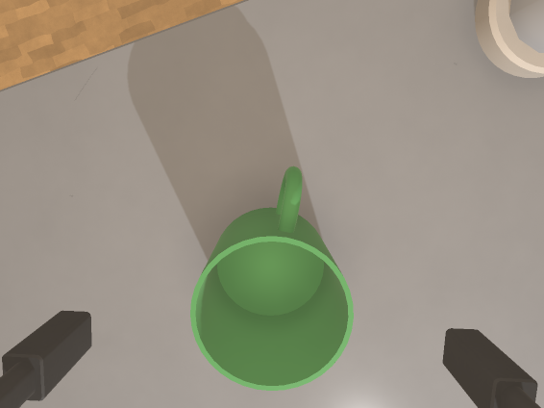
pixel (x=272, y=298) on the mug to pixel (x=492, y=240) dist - 18.1 centimetres
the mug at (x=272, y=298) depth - 30.1 centimetres
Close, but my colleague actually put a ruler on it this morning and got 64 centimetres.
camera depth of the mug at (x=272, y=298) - 64 centimetres
